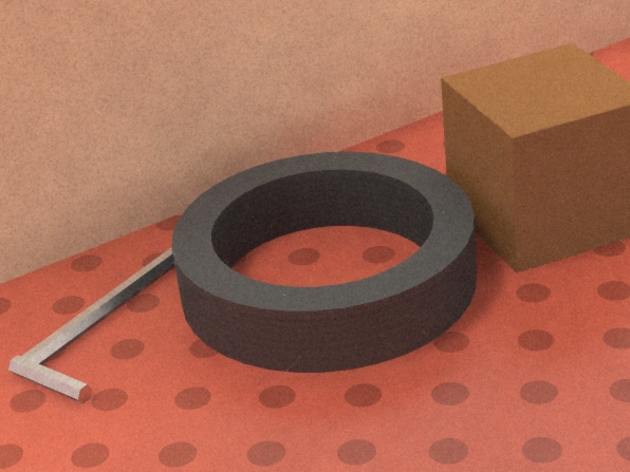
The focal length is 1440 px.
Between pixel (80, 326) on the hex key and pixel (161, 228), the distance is 7.1cm.
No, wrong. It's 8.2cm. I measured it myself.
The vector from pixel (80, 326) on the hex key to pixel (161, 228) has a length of 8.2cm.
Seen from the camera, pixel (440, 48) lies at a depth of 68.4cm.
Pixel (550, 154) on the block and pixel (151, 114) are 17.2cm apart.
